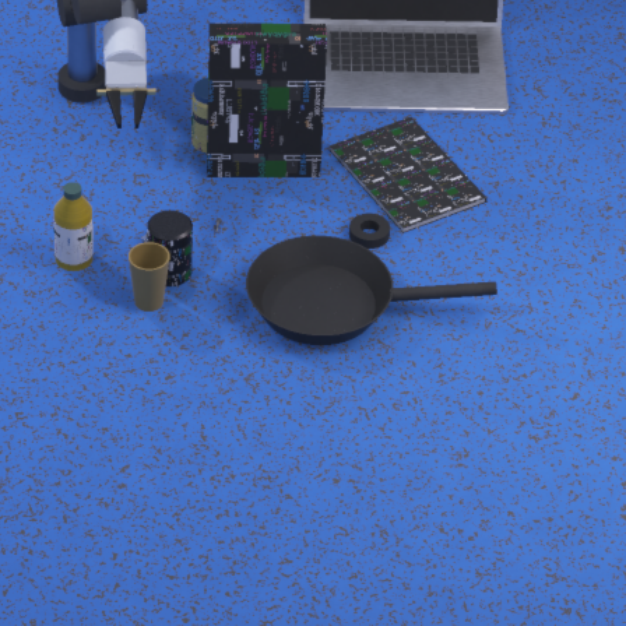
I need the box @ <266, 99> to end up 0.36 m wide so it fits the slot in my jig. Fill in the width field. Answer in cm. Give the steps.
Distance from the camera ≈ 513.1 cm
Endpoints: (208, 100), (323, 100)
Size in the image = 323 − 208 = 115 px
Focal length ≈ 3070 px
Real size = distance from the camera × size in the image ÷ focal length = 513.1 × 115 ÷ 3070 = 19.2 cm
